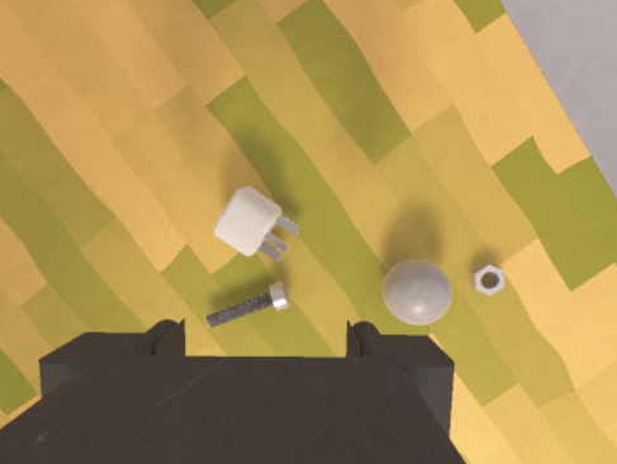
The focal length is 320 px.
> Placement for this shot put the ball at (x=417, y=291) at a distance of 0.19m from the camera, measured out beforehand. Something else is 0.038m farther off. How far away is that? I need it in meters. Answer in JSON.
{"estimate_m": 0.228}
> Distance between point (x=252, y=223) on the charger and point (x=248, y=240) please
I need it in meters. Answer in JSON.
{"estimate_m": 0.01}
